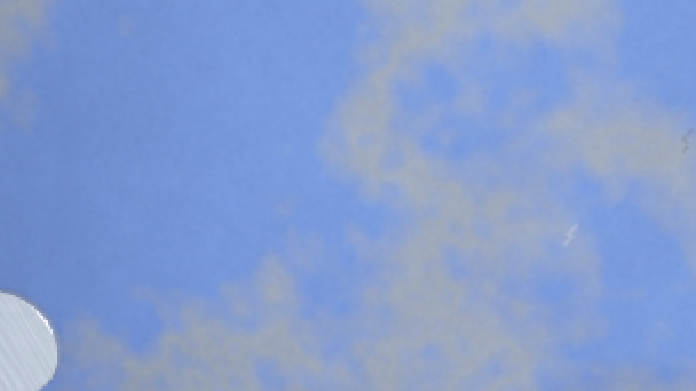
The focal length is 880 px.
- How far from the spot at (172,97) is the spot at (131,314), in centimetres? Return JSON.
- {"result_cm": 4.4}
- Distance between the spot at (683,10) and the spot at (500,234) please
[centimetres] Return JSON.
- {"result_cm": 4.8}
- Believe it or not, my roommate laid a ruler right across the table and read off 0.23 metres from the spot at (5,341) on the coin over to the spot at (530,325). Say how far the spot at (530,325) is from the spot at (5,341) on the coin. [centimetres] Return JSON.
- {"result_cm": 23}
